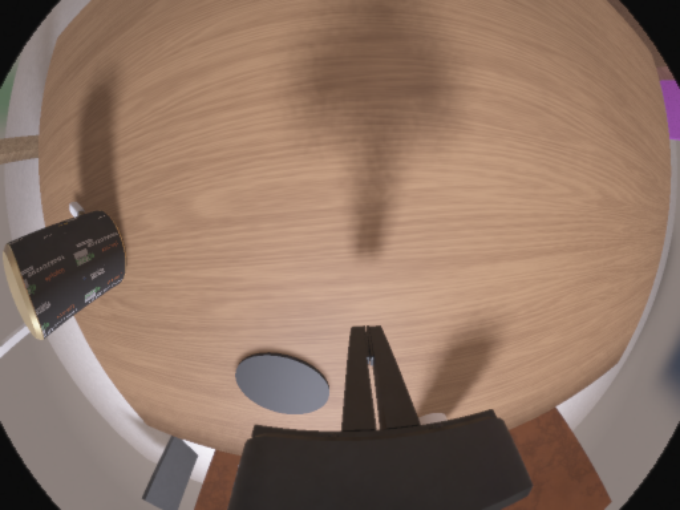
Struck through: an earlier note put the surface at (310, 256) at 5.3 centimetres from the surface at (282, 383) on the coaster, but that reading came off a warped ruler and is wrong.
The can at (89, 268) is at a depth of 10.3 centimetres.
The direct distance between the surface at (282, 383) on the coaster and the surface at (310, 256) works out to 12.1 centimetres.
